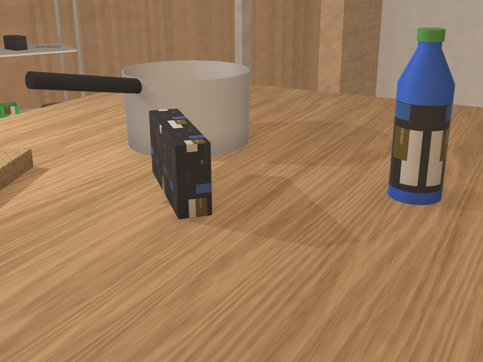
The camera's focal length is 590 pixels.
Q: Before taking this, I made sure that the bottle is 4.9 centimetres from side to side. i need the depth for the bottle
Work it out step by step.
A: True size ~ 4.9 cm (given)
Opposite edges: (394, 112), (450, 119)
Size in pixels = sqrt((450 - 394)**2 + (119 - 112)**2) = 56 px
Depth = focal length * true size / size in pixels = 590 * 4.9 / 56 = 51.6 cm
